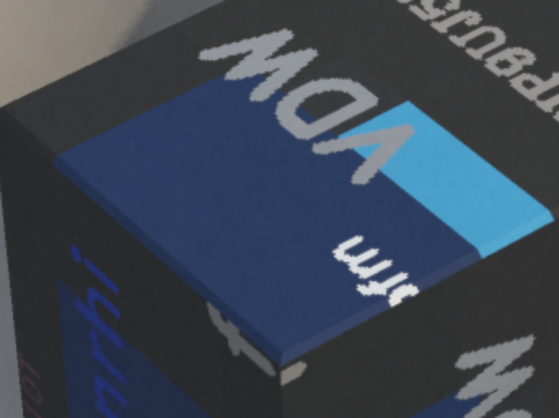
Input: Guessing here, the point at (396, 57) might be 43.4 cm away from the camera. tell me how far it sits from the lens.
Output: Around 40.9 cm.
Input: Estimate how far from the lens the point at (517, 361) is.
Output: Around 39.8 cm.
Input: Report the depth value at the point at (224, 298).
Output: Around 37.9 cm.
